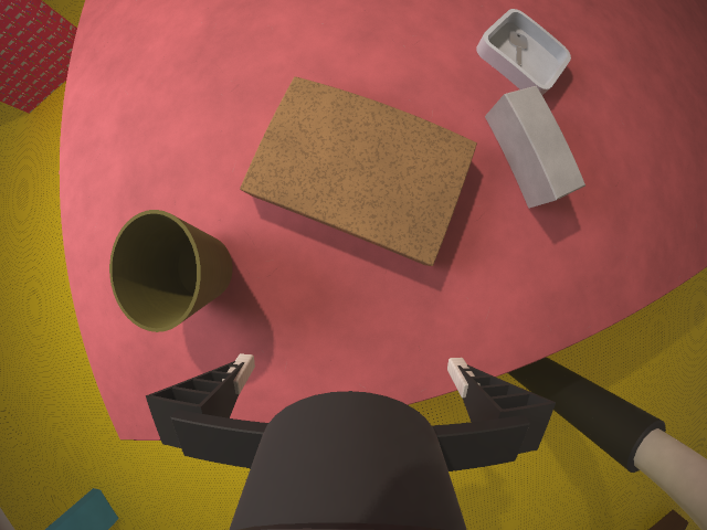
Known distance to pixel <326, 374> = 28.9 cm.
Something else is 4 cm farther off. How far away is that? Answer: 32.9 cm.
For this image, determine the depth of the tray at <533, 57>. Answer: ~27.3 cm.
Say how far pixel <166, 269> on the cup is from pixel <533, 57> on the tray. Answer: ~46.3 cm.
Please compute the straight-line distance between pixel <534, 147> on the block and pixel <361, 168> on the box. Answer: ~15.1 cm.
